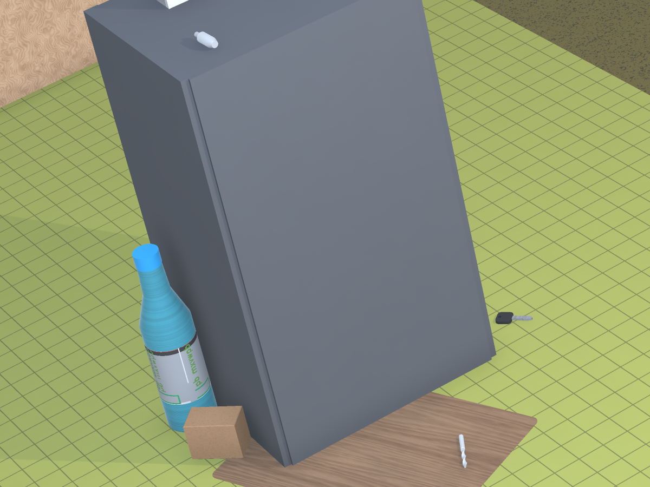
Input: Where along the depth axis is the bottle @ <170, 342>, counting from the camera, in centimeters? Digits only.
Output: 298
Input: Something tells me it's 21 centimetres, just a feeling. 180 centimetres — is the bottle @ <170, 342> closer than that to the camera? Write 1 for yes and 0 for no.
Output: 0
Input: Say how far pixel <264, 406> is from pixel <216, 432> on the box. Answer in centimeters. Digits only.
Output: 8
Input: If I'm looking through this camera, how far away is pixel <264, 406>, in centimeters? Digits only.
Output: 292
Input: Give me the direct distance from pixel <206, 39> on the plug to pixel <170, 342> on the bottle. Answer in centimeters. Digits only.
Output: 41
